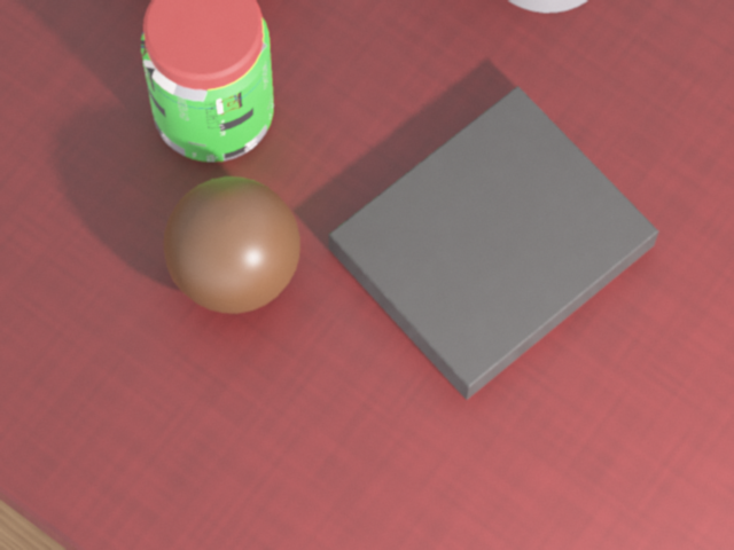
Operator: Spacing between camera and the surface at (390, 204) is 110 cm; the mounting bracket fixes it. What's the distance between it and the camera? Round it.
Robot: 110 cm
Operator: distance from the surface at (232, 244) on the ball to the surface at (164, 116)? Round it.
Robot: approx. 9 cm
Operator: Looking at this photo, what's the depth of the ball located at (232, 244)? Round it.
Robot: approx. 104 cm
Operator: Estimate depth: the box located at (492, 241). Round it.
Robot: approx. 109 cm
